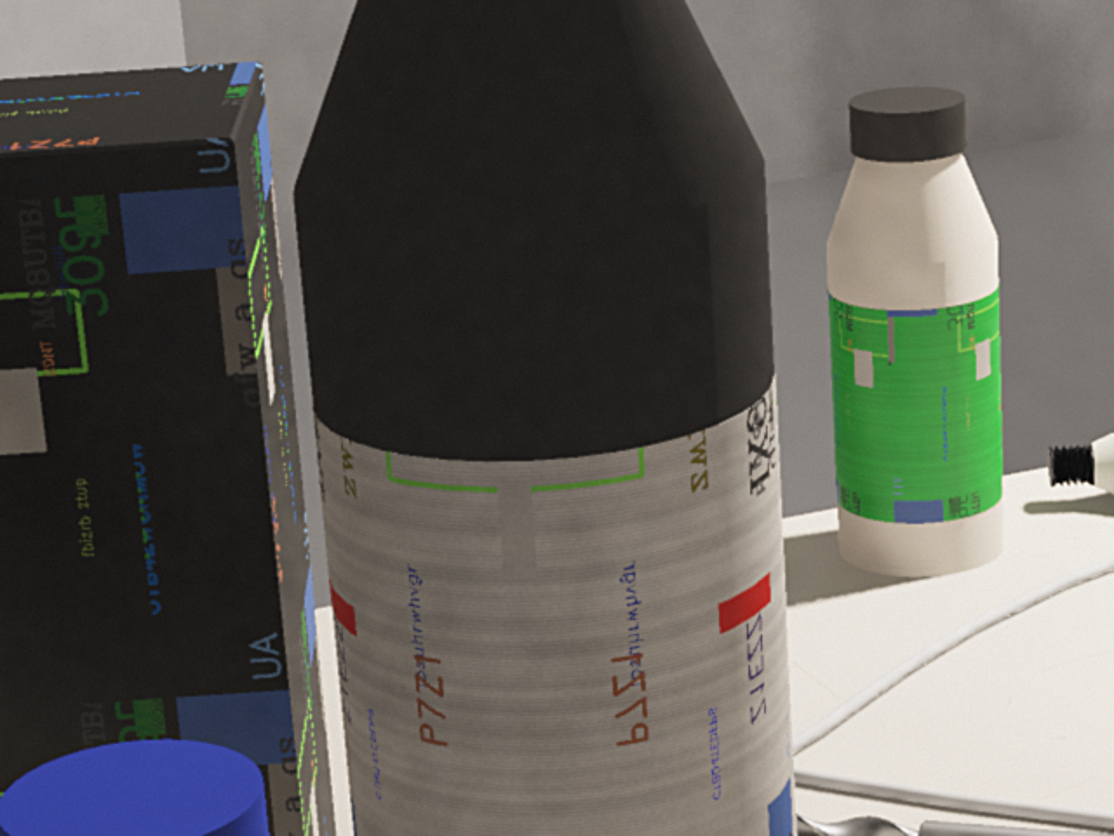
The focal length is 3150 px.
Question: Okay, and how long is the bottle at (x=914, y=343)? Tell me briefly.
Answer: The overall length of the bottle at (x=914, y=343) works out to 12.8 centimeters.

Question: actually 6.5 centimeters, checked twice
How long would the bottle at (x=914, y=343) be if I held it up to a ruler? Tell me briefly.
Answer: The true length of the bottle at (x=914, y=343), not its pixel size, is 6.5 centimeters.

